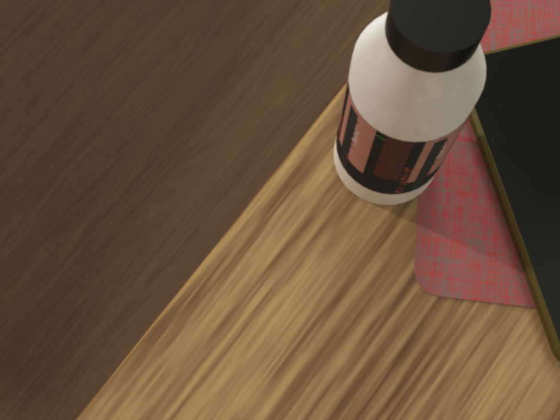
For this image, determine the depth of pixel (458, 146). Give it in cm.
Approximately 36.2 centimetres.

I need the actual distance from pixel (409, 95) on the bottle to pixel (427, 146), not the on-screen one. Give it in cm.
Roughly 3.2 centimetres in a straight line.

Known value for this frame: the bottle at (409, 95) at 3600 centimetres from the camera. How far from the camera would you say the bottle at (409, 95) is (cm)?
About 26.2 centimetres, going by the photo. Is 3600 centimetres a typo?

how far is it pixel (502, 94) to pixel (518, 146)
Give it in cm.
About 2.5 centimetres, straight-line.

